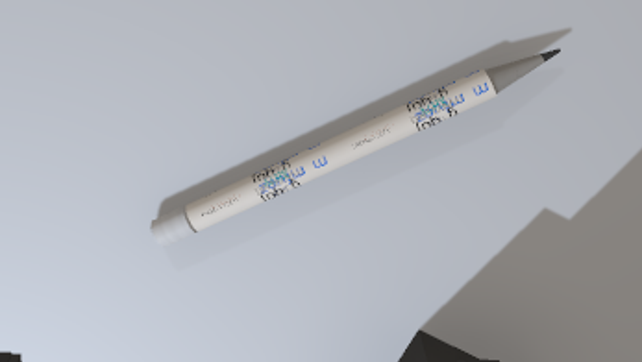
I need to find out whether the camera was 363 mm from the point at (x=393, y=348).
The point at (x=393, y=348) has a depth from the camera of 301 mm.
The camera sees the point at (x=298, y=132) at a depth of 274 mm.
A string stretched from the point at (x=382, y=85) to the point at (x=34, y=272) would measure 132 mm.
